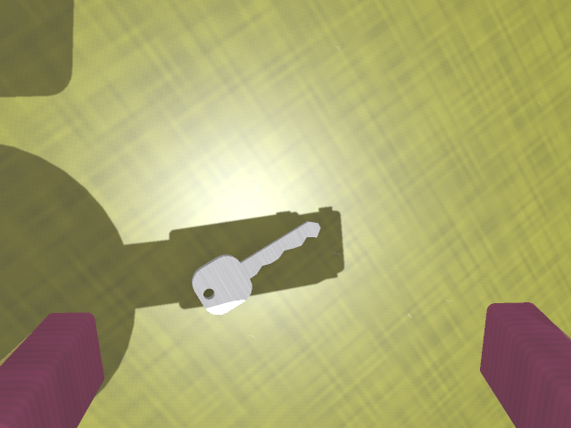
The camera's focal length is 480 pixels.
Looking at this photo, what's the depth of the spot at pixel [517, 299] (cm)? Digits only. 21.3
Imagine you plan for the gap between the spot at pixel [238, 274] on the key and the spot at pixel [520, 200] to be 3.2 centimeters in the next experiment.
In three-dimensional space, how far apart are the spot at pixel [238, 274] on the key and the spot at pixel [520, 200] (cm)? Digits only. 12.7
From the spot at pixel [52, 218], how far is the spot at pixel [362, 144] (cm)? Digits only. 11.2
